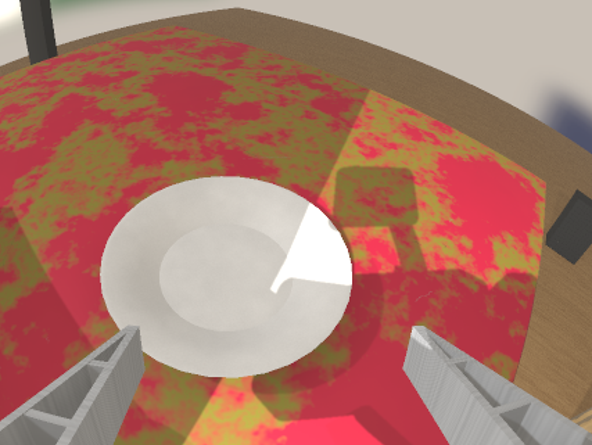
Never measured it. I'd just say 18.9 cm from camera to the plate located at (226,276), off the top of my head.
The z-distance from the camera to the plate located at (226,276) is 19.6 cm.
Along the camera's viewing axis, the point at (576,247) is 157.6 cm out.
